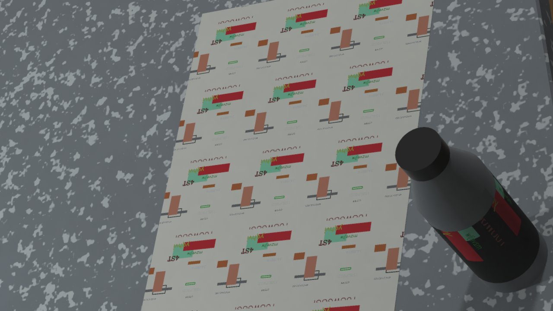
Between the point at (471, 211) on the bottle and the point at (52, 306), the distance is 40.5 centimeters.
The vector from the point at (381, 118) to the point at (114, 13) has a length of 30.8 centimeters.
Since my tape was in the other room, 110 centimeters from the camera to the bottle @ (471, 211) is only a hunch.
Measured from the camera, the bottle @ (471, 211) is 102 centimeters away.
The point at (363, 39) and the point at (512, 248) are 26.9 centimeters apart.
